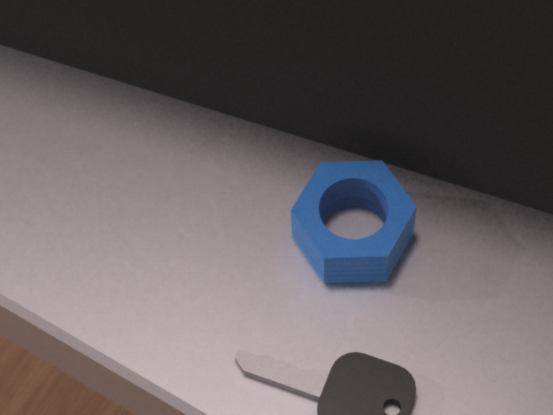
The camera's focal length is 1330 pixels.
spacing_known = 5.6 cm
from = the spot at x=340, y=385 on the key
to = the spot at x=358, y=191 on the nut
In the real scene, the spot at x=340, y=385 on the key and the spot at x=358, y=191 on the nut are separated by 5.6 cm, point to point.
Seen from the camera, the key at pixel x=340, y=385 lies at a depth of 34.5 cm.
